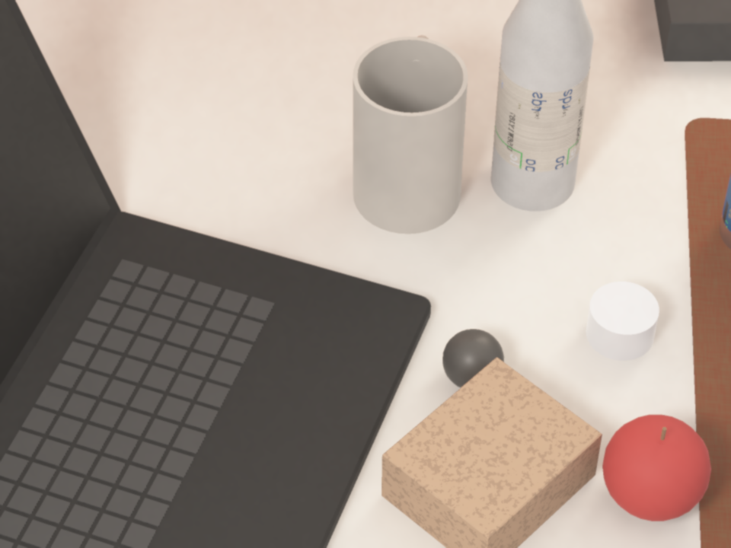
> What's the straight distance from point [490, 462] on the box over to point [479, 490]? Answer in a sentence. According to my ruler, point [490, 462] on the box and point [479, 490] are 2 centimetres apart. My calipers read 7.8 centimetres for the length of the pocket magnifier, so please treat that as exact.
The Euclidean distance from point [490, 462] on the box to point [479, 490] measures 2 centimetres.
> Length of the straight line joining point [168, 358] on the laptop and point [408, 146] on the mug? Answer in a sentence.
The distance from point [168, 358] on the laptop to point [408, 146] on the mug is 19.4 centimetres.
